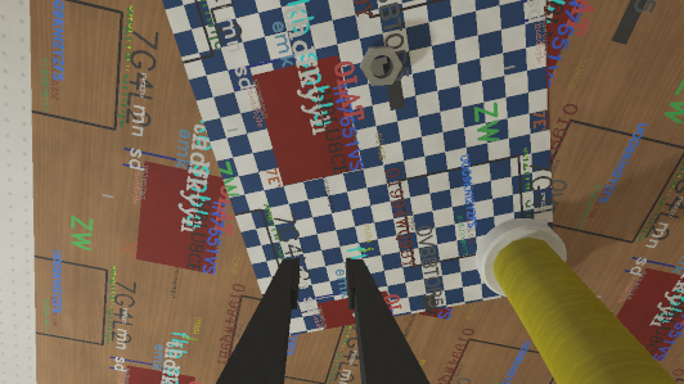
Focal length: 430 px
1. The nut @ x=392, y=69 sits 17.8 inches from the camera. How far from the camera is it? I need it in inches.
17.8
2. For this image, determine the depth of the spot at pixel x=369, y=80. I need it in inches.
17.9
